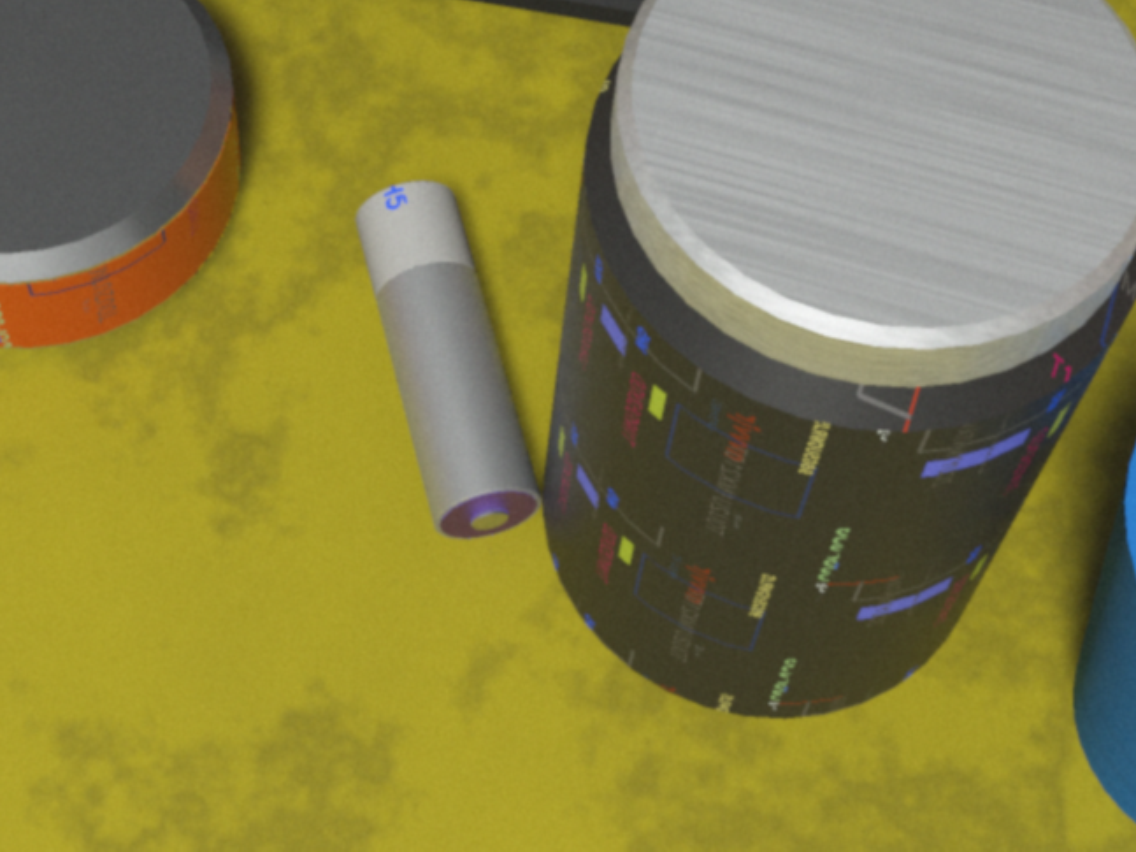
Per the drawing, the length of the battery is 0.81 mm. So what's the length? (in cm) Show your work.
0.81 mm can't be right, so I'll go by the picture.
Distance from the camera ≈ 45.0 cm
Edge pixels: (398, 184), (493, 533)
Span in pixels = √((493 - 398)² + (533 - 184)²) = 362 px
Focal length ≈ 2310 px
Physical span = distance from the camera · span in pixels / focal length = 45.0 · 362 / 2310 = 7.1 cm
